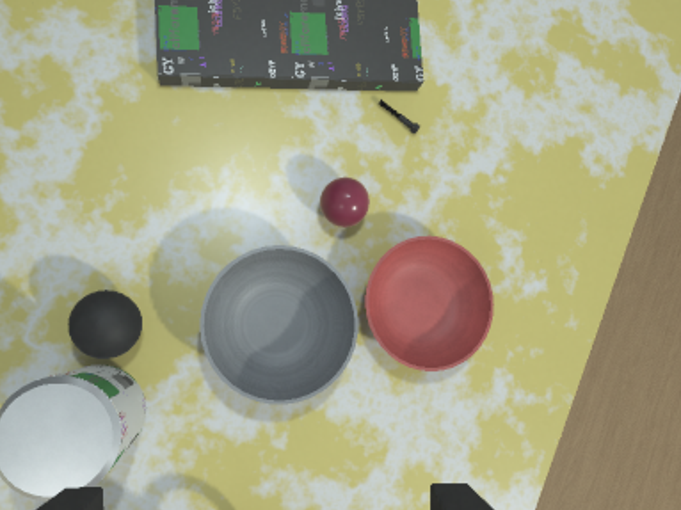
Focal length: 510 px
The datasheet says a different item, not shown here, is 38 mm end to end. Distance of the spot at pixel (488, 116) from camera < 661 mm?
Yes
